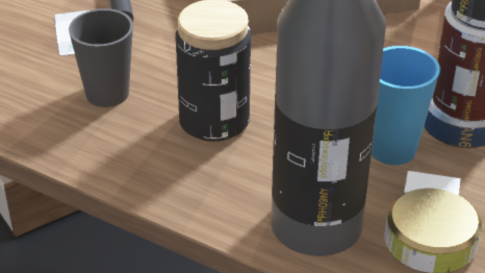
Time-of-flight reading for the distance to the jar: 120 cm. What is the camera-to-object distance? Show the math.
Depth = 120.0 cm (given)
Answer: 120.0 cm
